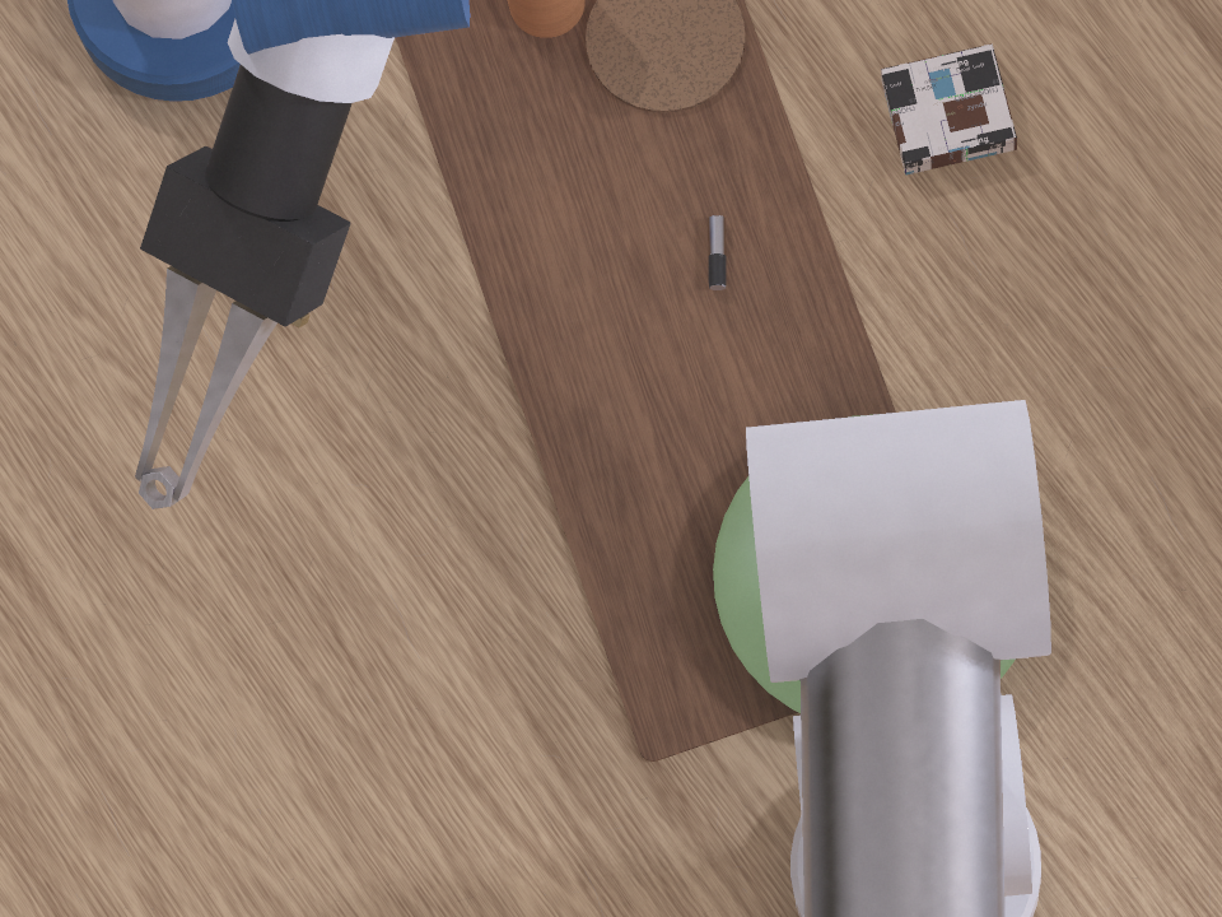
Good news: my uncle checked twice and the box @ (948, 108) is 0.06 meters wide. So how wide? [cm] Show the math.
Actual span ~ 6.0 cm, as given
So the width is 6.0 cm.
